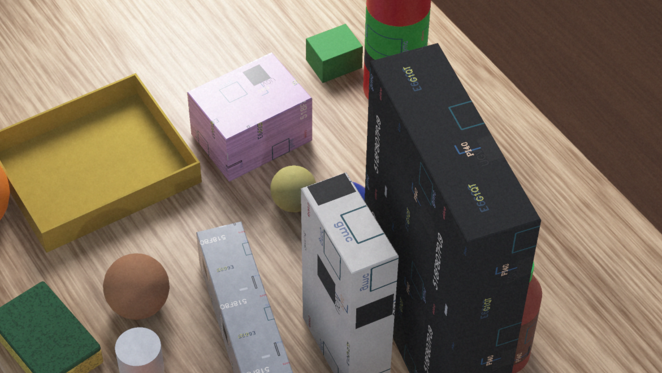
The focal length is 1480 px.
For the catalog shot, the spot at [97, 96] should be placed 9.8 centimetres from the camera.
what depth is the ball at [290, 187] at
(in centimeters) approx. 133.9 centimetres
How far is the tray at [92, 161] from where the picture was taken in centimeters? approx. 140.3 centimetres
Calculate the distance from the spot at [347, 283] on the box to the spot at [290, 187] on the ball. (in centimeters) approx. 23.2 centimetres
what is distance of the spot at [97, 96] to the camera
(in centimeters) approx. 143 centimetres
